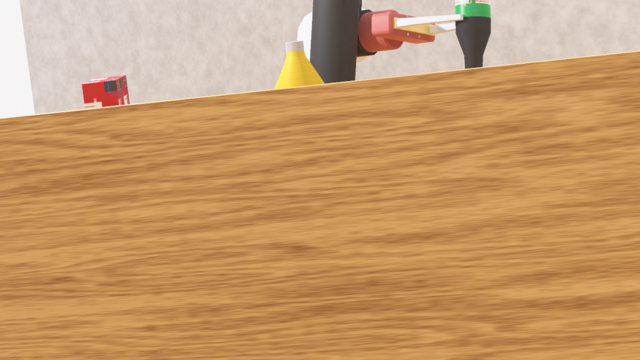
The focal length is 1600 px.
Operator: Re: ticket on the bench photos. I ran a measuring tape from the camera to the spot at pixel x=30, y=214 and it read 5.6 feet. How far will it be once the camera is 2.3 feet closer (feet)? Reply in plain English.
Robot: It works out to 3.3 feet.
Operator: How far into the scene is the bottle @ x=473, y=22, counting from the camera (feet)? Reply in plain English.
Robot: The camera is 7 feet from the bottle @ x=473, y=22.
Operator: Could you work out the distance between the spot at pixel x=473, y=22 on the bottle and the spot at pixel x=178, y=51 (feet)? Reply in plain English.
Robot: It comes to 12 feet.
